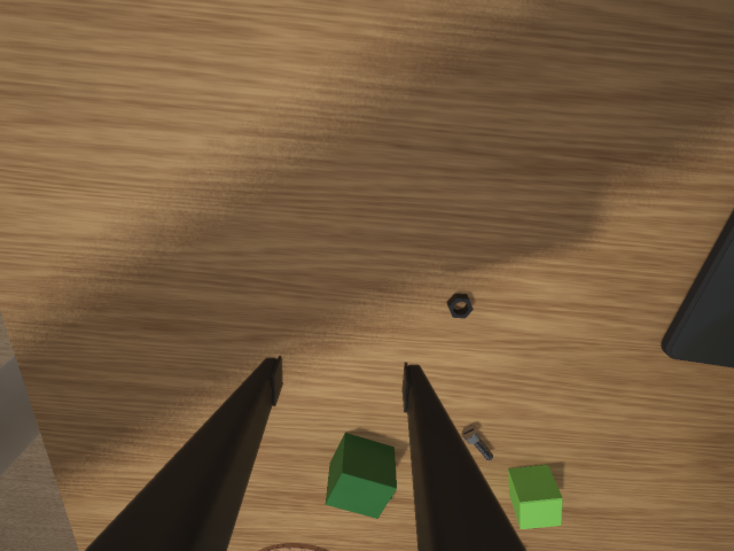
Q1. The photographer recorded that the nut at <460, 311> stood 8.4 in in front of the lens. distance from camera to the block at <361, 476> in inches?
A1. Depth: 9 in.

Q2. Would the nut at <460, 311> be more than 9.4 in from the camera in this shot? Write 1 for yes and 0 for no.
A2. 0

